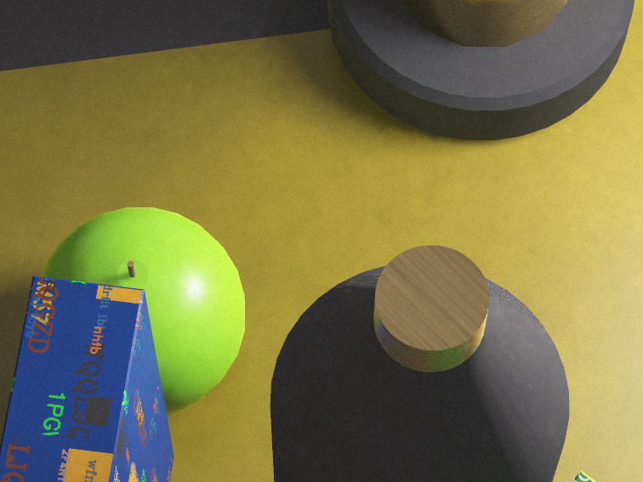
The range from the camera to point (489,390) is 63 cm.
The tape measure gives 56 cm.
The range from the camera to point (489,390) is 56 cm.
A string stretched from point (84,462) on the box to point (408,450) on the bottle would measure 12.2 cm.
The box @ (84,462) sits 64.8 cm from the camera.
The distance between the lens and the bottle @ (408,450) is 56.4 cm.
